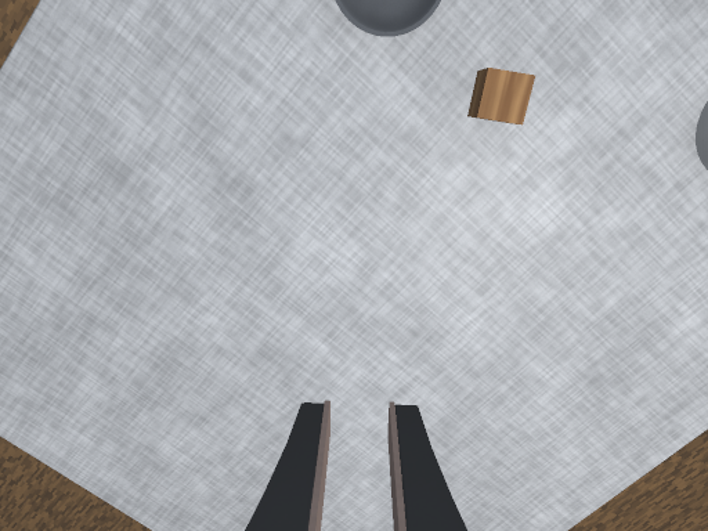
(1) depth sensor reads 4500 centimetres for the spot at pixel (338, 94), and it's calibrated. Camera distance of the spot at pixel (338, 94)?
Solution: 4500 centimetres can't be right. It looks like about 36.6 centimetres.
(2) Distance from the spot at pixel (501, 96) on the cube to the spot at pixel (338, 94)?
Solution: That's roughly 12.2 centimetres.
